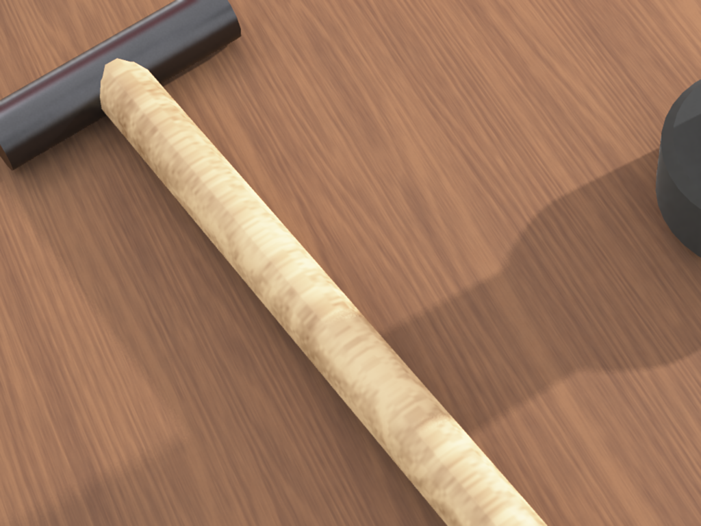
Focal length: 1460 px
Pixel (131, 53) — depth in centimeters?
58.9

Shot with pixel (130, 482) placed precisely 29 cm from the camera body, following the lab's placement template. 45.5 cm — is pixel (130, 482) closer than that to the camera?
yes

